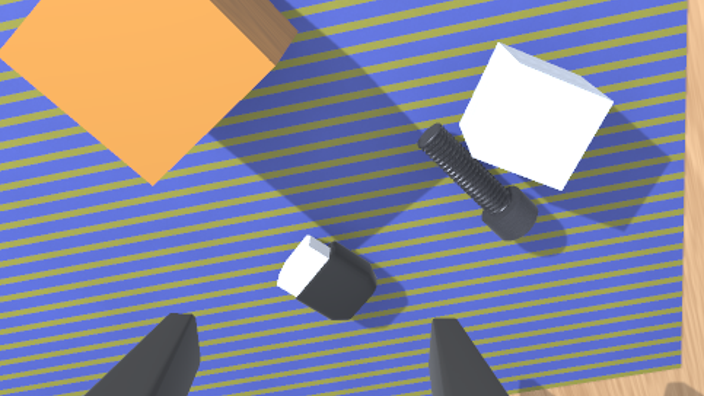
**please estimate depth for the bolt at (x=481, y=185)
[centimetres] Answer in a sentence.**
The bolt at (x=481, y=185) sits about 21.2 cm away.

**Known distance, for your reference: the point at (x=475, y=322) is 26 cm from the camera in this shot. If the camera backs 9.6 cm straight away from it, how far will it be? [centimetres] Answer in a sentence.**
Going by the figure you gave, it's 35.6 cm.

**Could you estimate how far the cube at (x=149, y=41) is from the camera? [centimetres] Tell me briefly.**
15.7 cm from the camera.

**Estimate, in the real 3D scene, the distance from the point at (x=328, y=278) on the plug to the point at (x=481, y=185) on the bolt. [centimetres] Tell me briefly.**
7 cm

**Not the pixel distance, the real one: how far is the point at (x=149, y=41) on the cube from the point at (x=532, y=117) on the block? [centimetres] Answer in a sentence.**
It comes to 11.6 cm.

